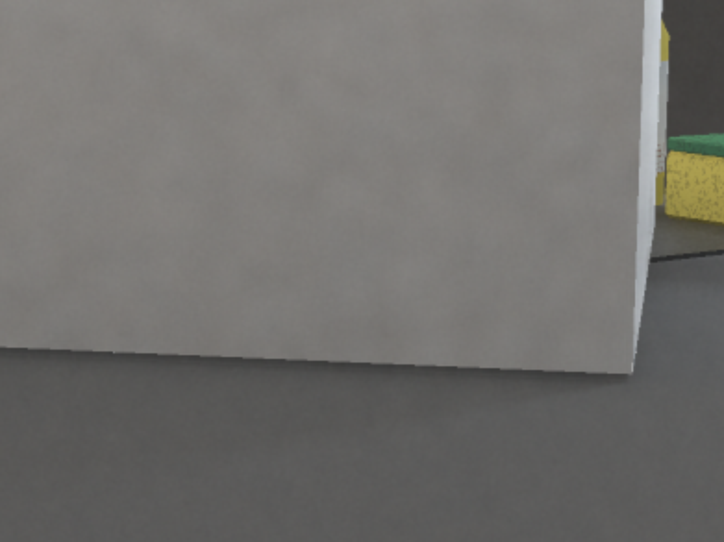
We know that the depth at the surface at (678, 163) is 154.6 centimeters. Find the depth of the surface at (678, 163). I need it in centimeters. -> 154.6
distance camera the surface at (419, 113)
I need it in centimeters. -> 112.6
